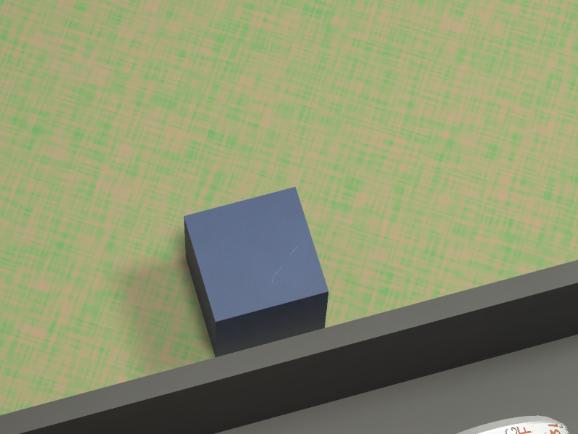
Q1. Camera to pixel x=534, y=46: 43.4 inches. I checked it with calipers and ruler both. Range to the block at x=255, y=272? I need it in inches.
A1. 39.6

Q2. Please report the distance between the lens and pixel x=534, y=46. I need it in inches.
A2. 43.4

